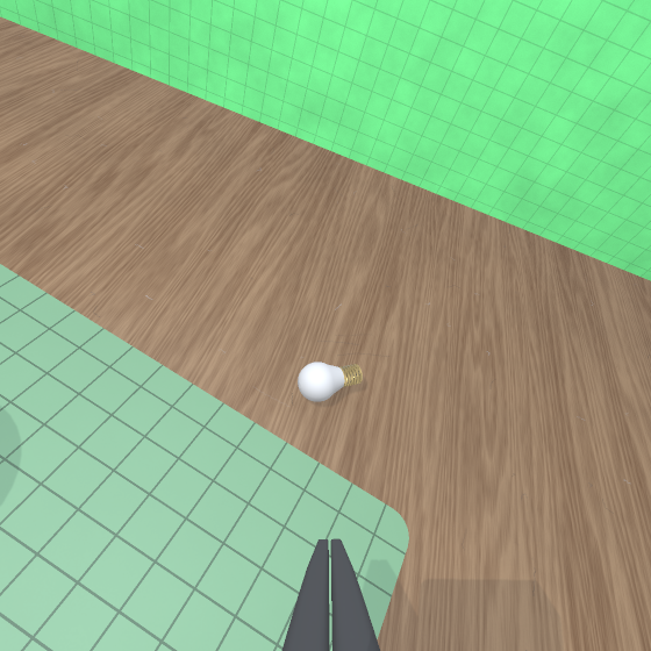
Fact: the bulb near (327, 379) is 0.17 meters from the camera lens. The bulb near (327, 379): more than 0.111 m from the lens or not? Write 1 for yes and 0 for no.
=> 1
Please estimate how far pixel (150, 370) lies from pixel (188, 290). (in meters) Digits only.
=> 0.045
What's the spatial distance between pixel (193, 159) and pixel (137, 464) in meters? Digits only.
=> 0.186
